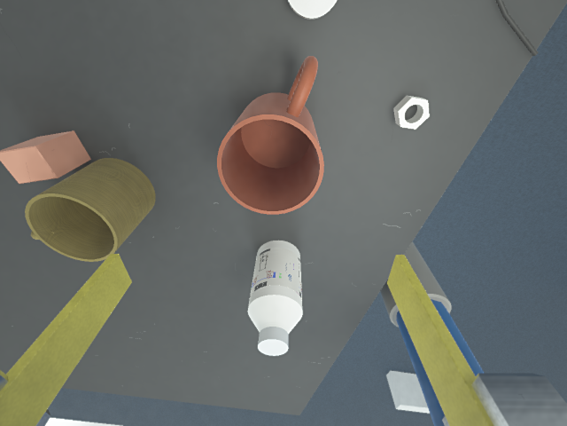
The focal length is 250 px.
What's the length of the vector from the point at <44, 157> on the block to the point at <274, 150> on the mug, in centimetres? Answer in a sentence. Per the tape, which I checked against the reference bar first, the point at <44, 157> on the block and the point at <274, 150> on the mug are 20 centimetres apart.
The point at <44, 157> on the block and the point at <274, 150> on the mug are 20 cm apart.
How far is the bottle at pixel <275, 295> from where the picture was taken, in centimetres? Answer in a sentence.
In camera coordinates, the bottle at pixel <275, 295> has a depth of 24.9 cm.
